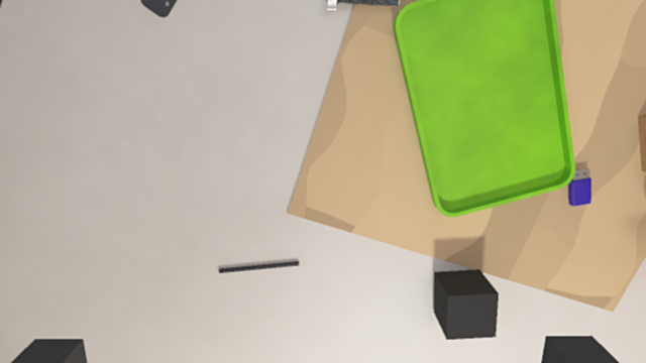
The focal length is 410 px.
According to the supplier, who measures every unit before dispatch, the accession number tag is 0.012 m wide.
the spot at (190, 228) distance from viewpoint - 0.389 m
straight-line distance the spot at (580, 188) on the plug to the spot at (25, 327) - 0.553 m
